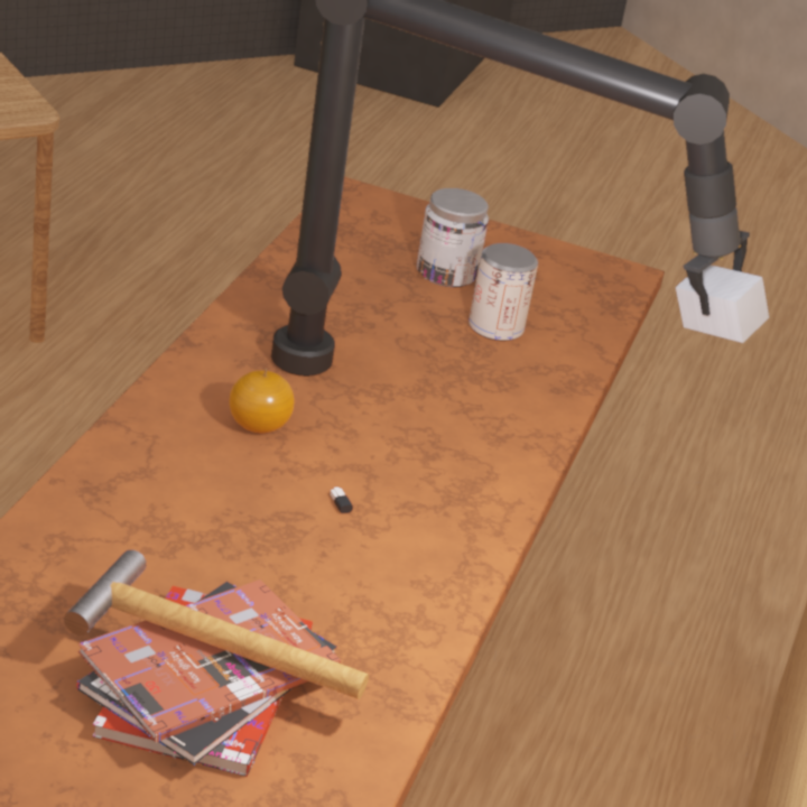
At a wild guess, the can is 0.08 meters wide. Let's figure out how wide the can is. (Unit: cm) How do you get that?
Depth ≈ 234.2 cm
Edges: (476, 286), (531, 297)
Size in the image = √((531 − 476)² + (297 − 286)²) = 56 px
Focal length ≈ 1810 px
Real size = depth × size in the image ÷ focal length = 234.2 × 56 ÷ 1810 = 7.2 cm
